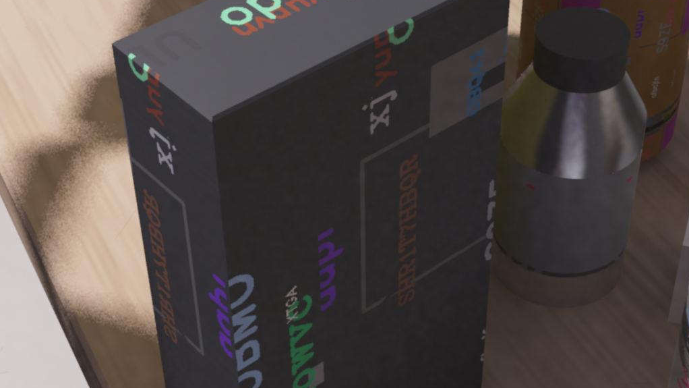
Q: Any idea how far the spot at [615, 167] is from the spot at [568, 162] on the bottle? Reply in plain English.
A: About 0.7 inches apart.
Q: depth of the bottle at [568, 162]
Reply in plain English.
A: About 17.2 inches from the camera.
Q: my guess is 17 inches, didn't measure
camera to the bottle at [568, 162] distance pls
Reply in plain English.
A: Around 17.2 inches.
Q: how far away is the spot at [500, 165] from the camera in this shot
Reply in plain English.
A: Roughly 18.2 inches from the viewpoint.
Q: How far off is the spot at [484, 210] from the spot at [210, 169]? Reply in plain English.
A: About 4.3 inches apart.
